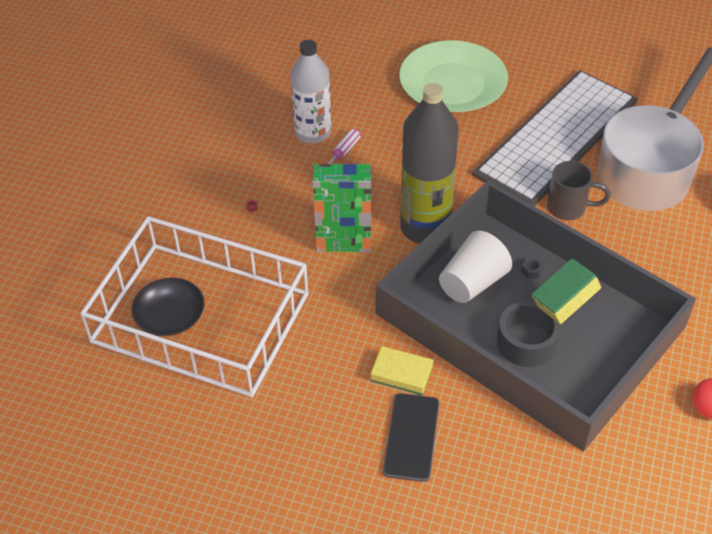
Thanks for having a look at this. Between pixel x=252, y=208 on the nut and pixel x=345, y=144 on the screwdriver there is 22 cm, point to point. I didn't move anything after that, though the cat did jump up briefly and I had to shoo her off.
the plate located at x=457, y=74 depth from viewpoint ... 220 cm
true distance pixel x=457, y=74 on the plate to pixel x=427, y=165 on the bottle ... 48 cm
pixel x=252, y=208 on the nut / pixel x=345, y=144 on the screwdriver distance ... 22 cm
